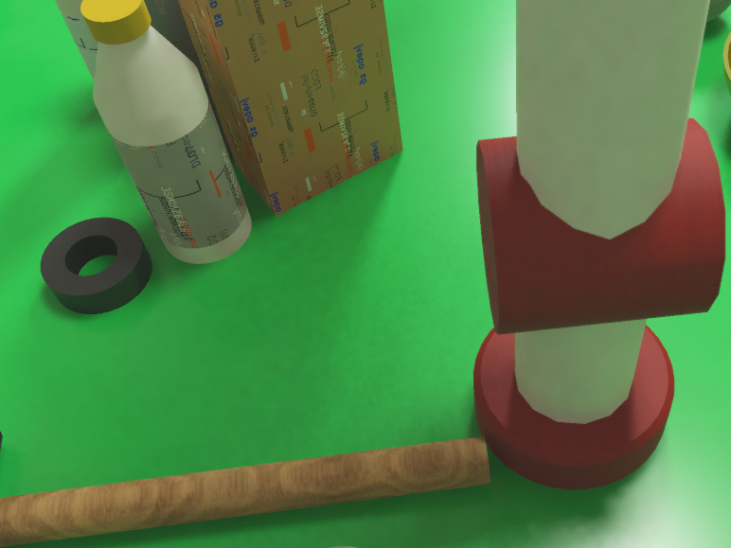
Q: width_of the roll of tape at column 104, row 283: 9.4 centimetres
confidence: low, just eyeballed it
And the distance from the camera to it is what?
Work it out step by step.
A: Physical size: about 6.0 cm
Edge pixels: (50, 289), (143, 242)
Apparent size = sqrt((143 - 50)^2 + (289 - 242)^2) = 104 px
Focal length: about 890 px
Distance from the camera = focal length * physical size / apparent size = 890 * 6.0 / 104 = 51.3 cm
